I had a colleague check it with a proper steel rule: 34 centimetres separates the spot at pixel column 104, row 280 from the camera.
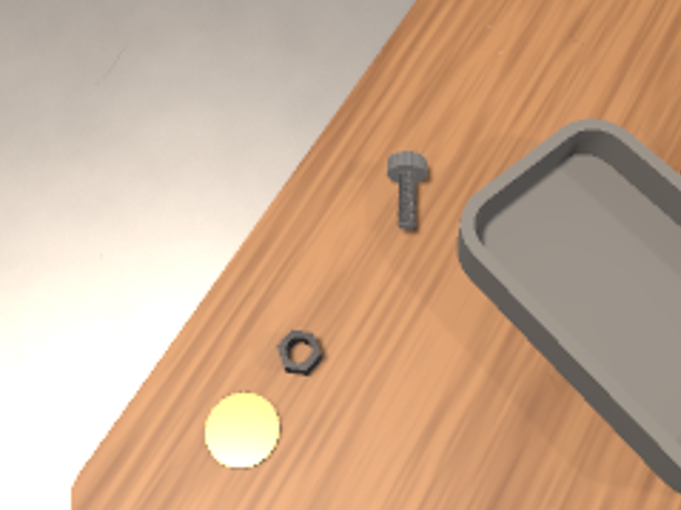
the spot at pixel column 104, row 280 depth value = 34 centimetres
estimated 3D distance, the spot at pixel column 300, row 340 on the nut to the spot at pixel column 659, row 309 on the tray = 14.3 centimetres
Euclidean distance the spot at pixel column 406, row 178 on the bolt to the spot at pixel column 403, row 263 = 3.7 centimetres
